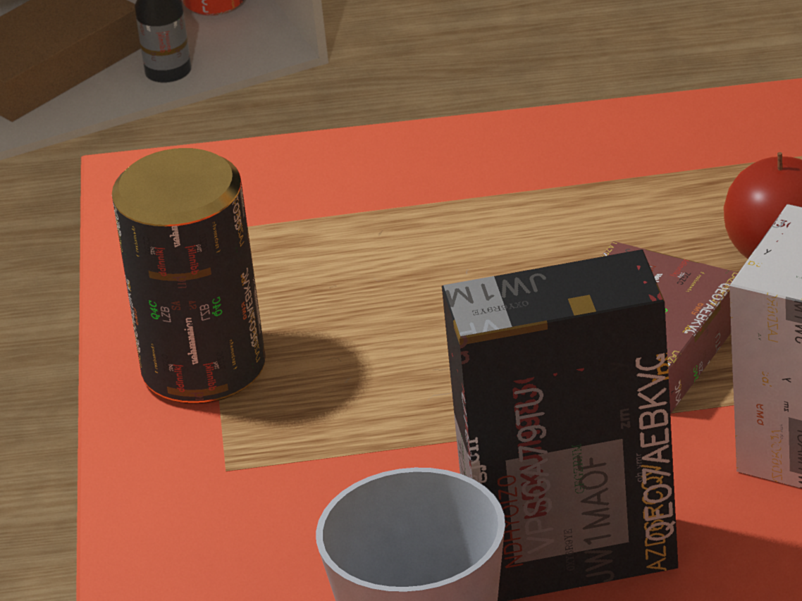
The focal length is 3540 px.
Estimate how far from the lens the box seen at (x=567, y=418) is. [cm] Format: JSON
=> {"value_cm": 164}
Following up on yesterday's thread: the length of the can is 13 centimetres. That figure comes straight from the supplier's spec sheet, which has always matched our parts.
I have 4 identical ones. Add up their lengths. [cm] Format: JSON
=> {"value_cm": 52}
